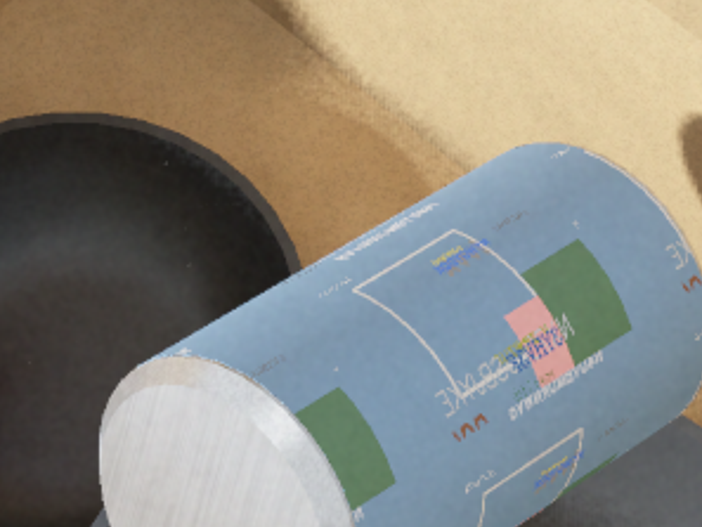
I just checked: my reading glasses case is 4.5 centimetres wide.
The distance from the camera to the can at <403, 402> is 79 centimetres.
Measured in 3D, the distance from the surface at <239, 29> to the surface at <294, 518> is 30 centimetres.
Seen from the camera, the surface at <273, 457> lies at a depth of 78 centimetres.
